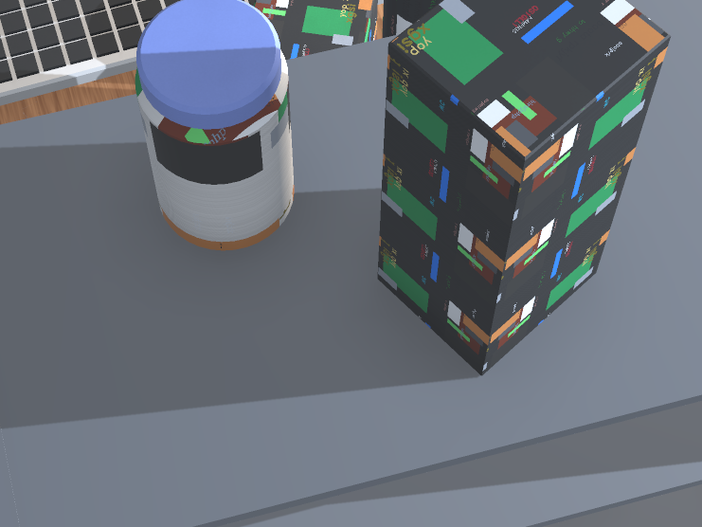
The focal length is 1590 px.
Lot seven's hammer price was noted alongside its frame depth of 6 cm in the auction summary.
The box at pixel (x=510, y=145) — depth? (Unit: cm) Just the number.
55.3
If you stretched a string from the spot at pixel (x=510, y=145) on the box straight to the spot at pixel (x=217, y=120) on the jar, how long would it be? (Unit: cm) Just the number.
14.4
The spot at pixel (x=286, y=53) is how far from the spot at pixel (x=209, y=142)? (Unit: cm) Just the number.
25.7
